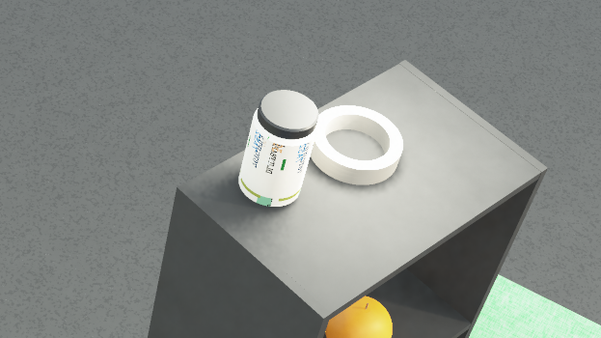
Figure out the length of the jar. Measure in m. 0.13
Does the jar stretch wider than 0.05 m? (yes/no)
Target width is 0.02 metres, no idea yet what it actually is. Yes
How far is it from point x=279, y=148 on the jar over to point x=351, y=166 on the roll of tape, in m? 0.13
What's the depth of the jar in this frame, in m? 1.49
